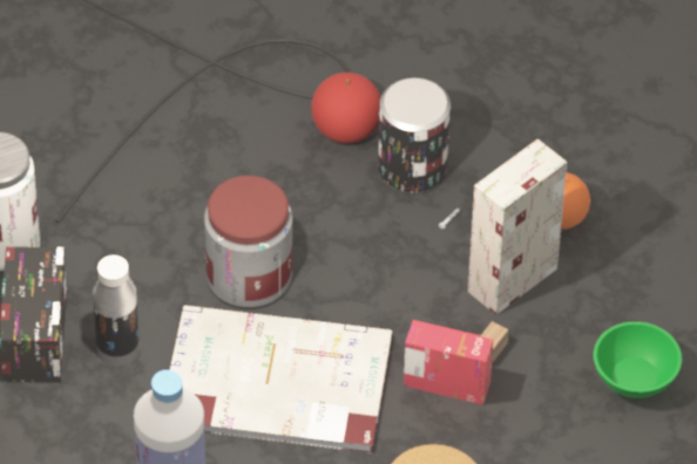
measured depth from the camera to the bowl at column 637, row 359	3.69 m.
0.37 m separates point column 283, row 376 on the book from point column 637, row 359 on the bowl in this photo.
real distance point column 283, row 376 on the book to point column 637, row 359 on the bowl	0.37 m.
